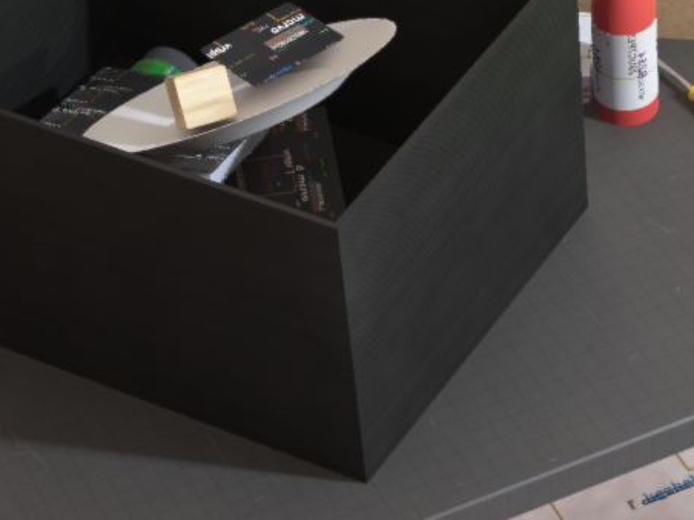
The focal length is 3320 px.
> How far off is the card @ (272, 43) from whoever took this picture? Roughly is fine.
224 centimetres
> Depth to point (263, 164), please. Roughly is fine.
231 centimetres
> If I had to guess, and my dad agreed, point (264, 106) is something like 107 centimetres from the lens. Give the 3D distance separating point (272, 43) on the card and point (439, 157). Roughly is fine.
20 centimetres
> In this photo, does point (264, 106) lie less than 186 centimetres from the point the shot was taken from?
No
